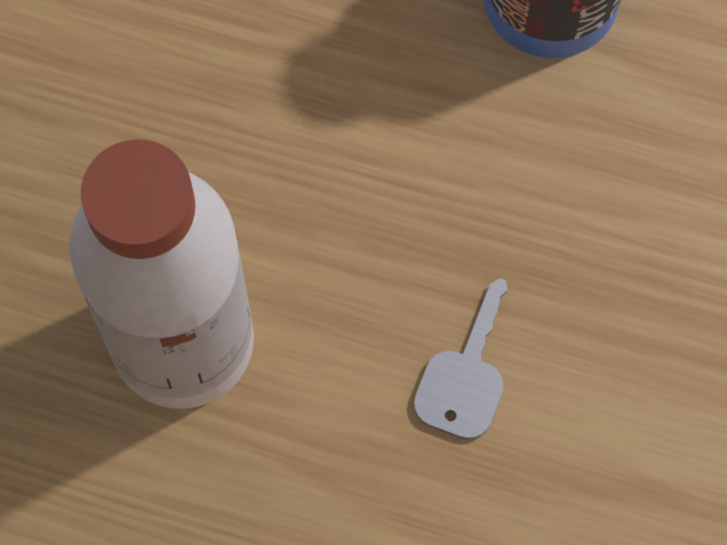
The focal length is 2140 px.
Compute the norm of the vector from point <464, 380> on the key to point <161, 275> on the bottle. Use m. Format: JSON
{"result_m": 0.15}
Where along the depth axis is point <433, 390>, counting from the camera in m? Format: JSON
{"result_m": 0.71}
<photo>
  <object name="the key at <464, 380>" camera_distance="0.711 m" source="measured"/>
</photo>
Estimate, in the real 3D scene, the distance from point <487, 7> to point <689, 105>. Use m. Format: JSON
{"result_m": 0.078}
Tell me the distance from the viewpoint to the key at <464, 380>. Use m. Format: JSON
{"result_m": 0.711}
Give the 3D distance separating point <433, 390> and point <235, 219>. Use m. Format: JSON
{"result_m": 0.091}
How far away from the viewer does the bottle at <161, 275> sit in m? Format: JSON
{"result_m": 0.596}
